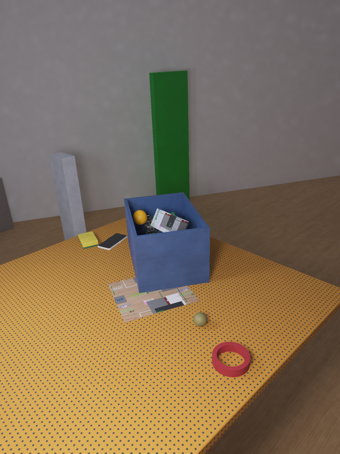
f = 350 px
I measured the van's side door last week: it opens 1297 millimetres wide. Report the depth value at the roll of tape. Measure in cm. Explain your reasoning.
Actual span ≈ 9.9 cm
Edge pixels: (212, 359), (250, 359)
Span in the image = 250 - 212 = 38 px
Depth = focal length × actual span / span in the image = 350 × 9.9 / 38 = 91.2 cm
